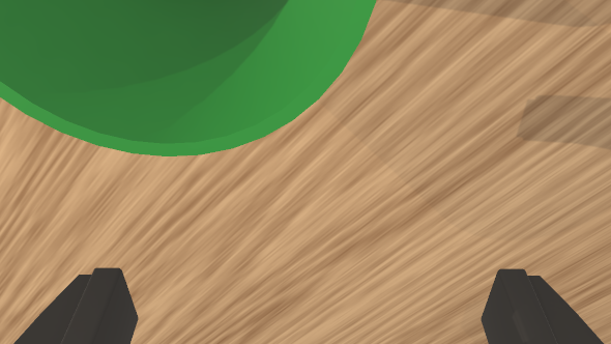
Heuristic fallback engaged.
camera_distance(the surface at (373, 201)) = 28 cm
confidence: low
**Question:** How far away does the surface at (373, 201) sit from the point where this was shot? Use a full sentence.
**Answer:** In camera coordinates, the surface at (373, 201) has a depth of 20.6 cm.

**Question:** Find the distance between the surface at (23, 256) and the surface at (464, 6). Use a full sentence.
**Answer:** The straight-line distance between the surface at (23, 256) and the surface at (464, 6) is 20.9 cm.

